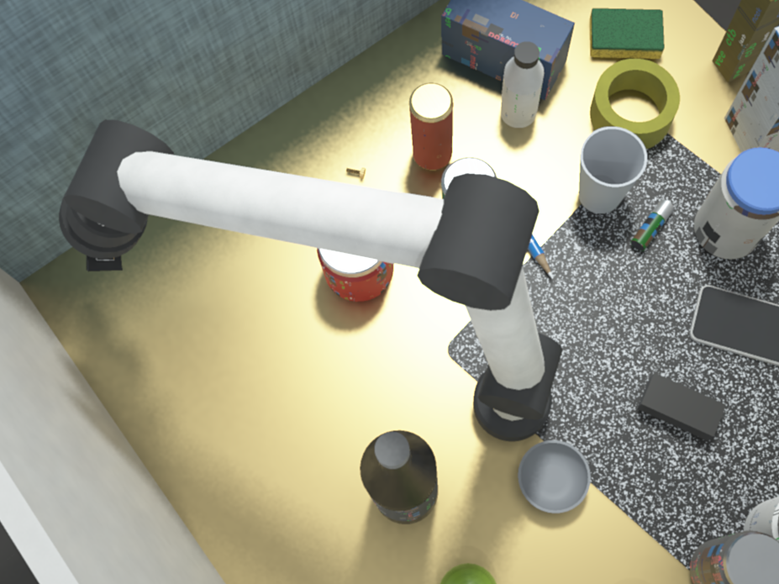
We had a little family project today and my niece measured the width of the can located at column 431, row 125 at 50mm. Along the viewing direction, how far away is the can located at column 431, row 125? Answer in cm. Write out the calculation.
Real size ≈ 5.0 cm (as stated)
Opposite edges: (411, 126), (452, 126)
Size in the image = 452 − 411 = 41 px
Focal length ≈ 940 px
Depth = focal length × real size ÷ size in the image = 940 × 5.0 ÷ 41 = 114.6 cm
